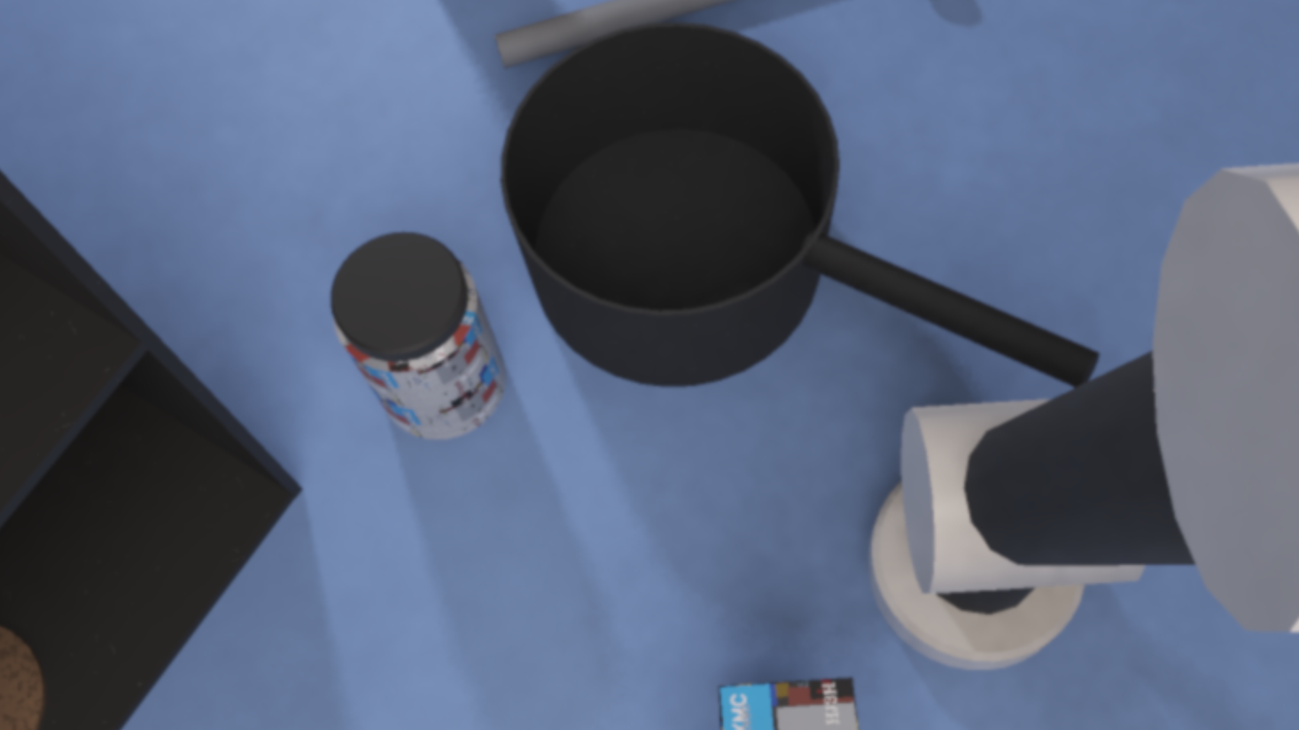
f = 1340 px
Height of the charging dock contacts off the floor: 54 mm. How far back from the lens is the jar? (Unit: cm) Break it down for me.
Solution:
Real size ≈ 7.7 cm
Edges: (362, 372), (480, 296)
Size in pixels = sqrt((480 - 362)^2 + (372 - 296)^2) = 140 px
Depth = focal length * real size / size in pixels = 1340 * 7.7 / 140 = 73.7 cm
